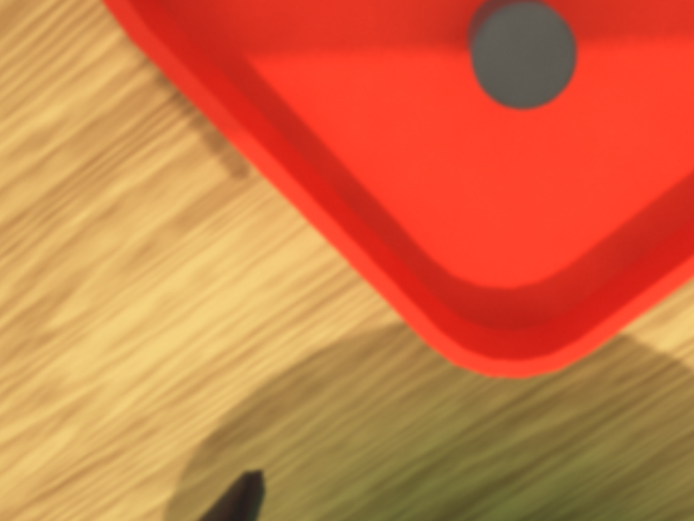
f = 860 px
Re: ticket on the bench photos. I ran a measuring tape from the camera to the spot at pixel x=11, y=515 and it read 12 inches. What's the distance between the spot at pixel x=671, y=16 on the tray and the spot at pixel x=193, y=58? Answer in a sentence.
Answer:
The segment joining the spot at pixel x=671, y=16 on the tray and the spot at pixel x=193, y=58 has a length of 5 inches.
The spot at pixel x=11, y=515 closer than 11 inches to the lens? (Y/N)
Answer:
N
